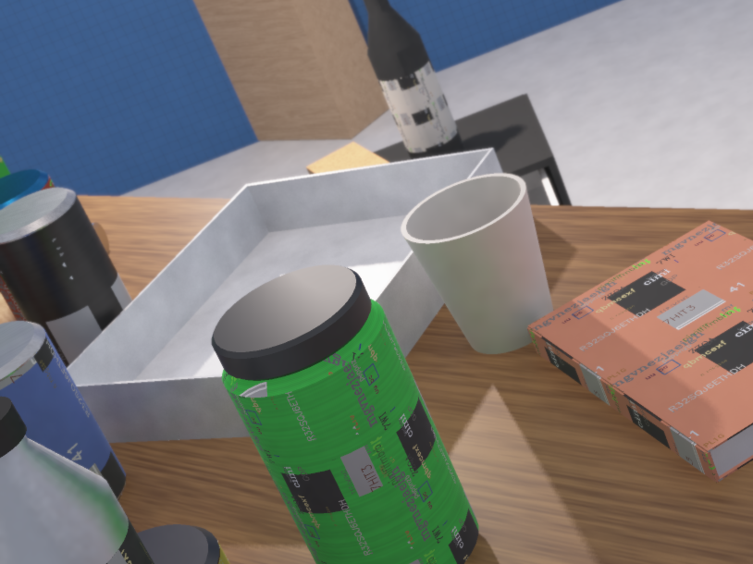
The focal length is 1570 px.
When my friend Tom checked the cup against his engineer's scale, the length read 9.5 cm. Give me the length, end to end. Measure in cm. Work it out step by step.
Real size ≈ 9.5 cm (as stated)
Answer: 9.5 cm
